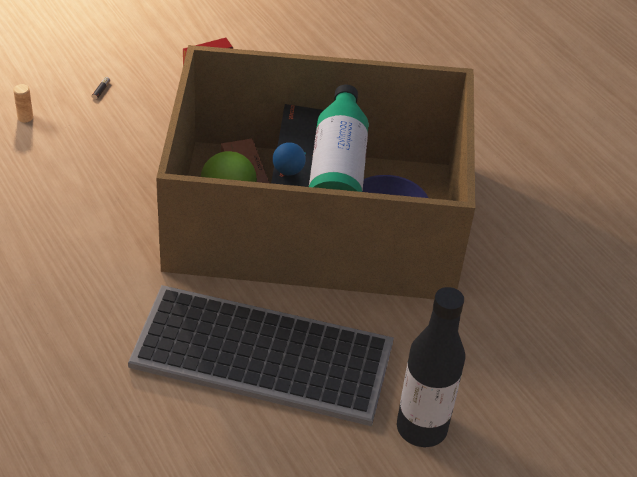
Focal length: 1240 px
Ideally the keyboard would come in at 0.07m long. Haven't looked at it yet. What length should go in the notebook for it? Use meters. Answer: 0.3m
